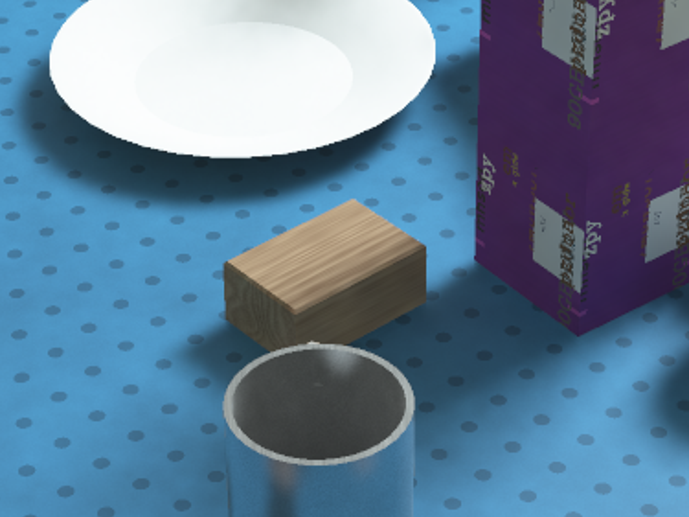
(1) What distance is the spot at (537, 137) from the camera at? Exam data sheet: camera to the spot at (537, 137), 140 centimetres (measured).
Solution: 140 centimetres
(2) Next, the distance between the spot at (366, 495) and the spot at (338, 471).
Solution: Approximately 2.4 centimetres
